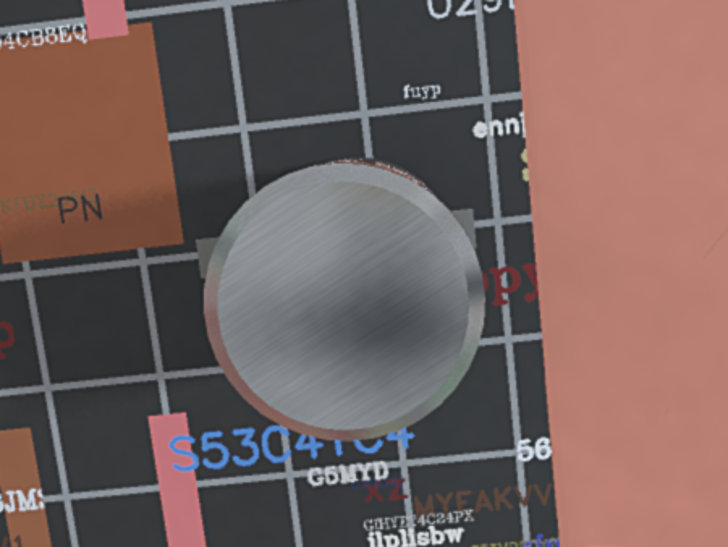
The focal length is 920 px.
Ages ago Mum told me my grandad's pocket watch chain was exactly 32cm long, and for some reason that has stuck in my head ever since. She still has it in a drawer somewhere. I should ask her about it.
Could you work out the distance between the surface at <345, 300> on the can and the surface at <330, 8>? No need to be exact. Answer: 15cm
